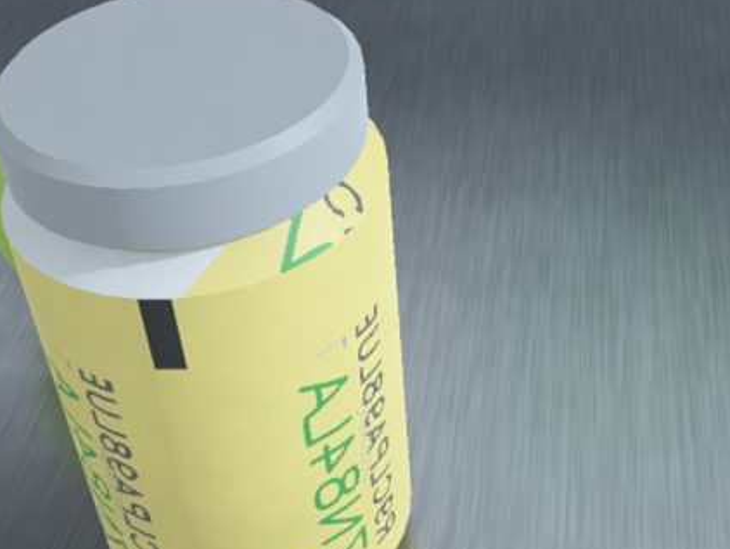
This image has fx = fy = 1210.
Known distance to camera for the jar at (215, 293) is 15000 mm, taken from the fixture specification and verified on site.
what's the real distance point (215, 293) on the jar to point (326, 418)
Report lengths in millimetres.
36 mm
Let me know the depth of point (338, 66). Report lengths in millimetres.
184 mm
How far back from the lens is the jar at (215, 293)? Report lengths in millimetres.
It looks closer to 176 mm, so I'd double-check that 15000 mm.
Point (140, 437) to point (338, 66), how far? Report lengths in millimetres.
68 mm
